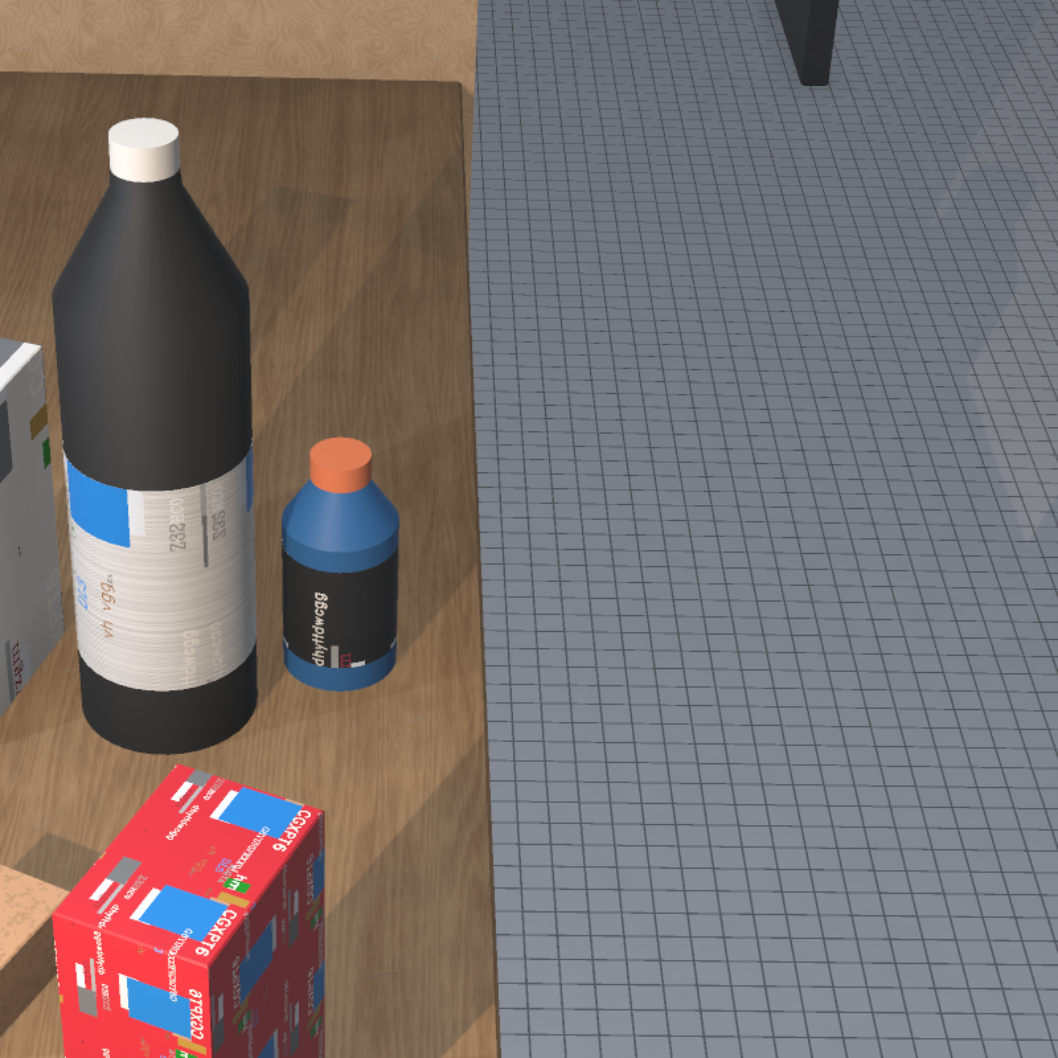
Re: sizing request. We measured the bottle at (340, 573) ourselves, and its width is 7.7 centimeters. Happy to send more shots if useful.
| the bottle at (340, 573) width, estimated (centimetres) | 7.7 |
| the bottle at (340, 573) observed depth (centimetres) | 159.4 |
